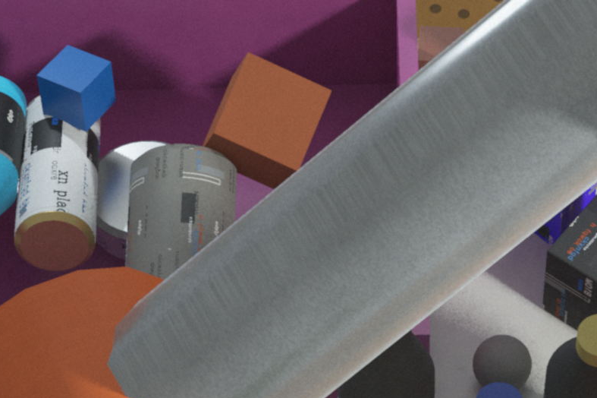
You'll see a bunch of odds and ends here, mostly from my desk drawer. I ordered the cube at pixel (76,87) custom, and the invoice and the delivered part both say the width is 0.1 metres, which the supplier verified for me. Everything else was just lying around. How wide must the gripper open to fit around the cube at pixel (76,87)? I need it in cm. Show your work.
Physical size ≈ 10.0 cm (your figure)
No estimate is needed, so the answer is 10.0 cm.
